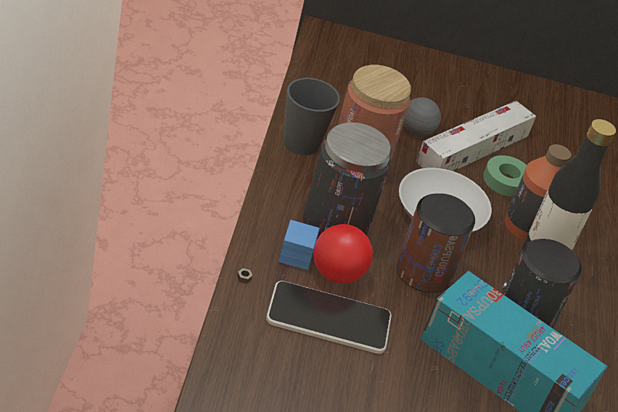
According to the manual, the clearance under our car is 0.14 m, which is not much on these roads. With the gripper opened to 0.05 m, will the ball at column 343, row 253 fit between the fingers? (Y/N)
N.

